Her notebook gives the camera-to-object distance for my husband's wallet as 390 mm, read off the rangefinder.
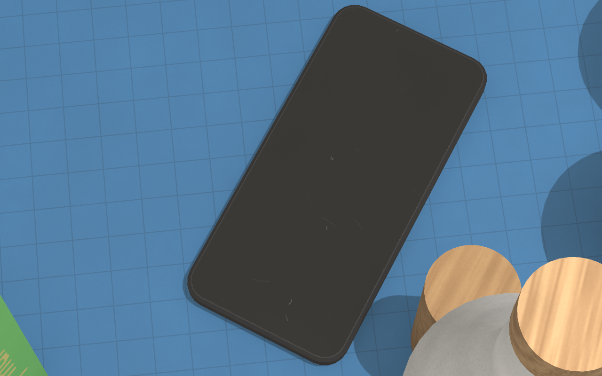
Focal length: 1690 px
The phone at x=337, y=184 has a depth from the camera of 750 mm.
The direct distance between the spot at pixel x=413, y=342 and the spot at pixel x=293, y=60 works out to 146 mm.
